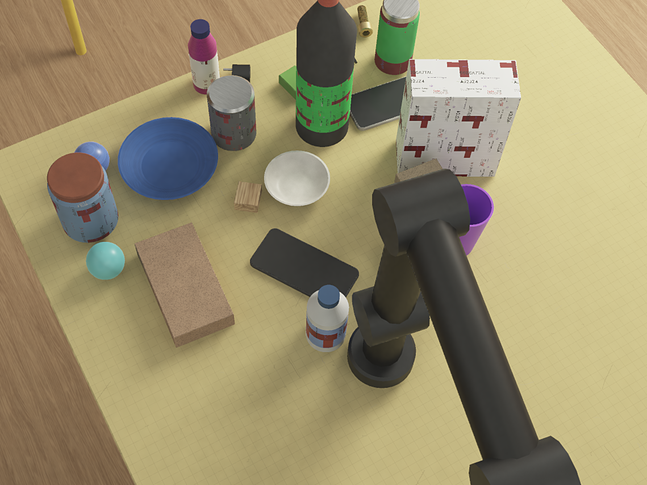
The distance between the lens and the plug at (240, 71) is 63.9 inches.
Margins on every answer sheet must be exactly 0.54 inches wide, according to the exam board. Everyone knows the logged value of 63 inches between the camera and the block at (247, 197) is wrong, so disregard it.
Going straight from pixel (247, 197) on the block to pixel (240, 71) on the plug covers 9.9 inches.
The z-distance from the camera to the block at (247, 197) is 59.2 inches.
